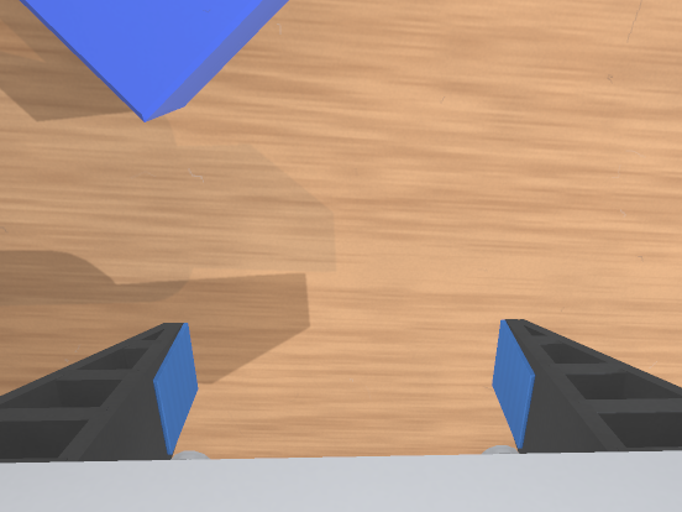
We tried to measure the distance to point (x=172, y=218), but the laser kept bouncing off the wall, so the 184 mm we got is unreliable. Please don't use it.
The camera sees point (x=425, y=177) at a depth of 144 mm.
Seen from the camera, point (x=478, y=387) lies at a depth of 169 mm.
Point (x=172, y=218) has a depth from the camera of 147 mm.
